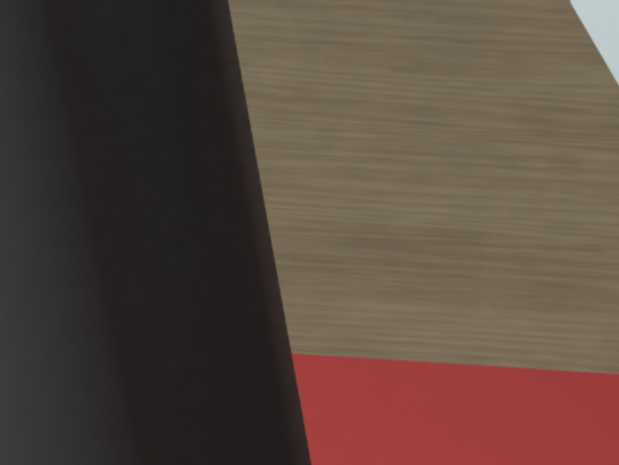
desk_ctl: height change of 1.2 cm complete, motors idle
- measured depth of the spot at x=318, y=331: 226.5 cm.
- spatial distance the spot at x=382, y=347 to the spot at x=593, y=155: 29 cm.
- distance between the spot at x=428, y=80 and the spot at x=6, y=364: 196.3 cm.
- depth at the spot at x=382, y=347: 224.9 cm.
